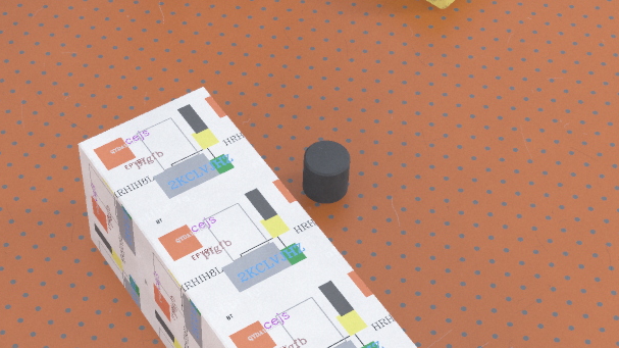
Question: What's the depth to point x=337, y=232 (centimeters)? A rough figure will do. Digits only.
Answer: 76

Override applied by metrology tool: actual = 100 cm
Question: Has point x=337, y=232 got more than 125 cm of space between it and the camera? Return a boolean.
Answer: False

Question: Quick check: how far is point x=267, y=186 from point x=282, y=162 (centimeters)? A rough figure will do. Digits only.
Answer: 14

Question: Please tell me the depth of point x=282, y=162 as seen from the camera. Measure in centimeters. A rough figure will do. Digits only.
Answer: 104

